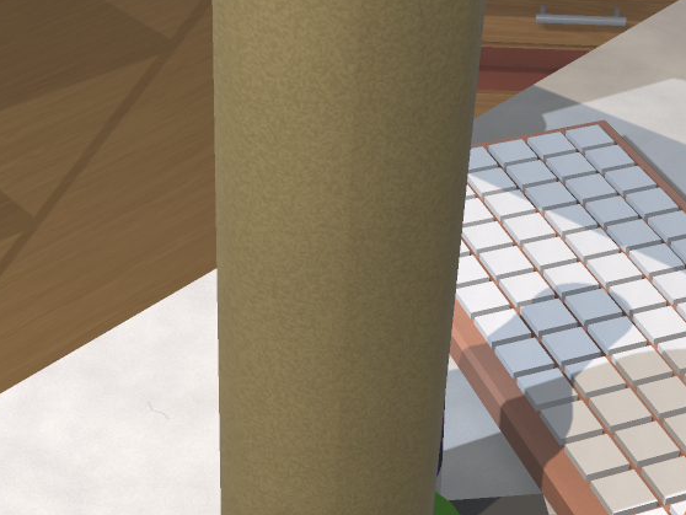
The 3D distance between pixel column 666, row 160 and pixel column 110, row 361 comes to 27.7 cm.
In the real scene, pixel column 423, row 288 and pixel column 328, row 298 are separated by 1.7 cm, point to point.
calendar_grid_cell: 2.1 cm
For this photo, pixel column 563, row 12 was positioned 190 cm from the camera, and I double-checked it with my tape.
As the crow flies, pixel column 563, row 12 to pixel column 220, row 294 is 169.3 cm.
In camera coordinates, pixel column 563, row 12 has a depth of 190 cm.
